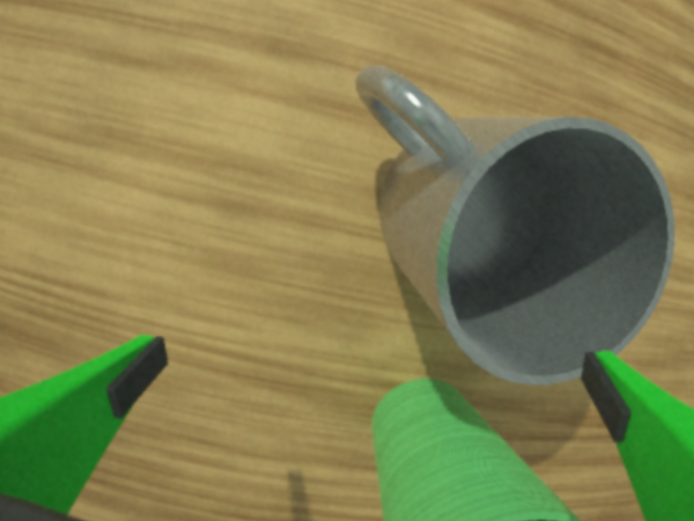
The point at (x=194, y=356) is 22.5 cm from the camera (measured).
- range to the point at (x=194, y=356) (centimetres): 22.5
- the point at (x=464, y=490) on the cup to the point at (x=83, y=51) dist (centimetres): 22
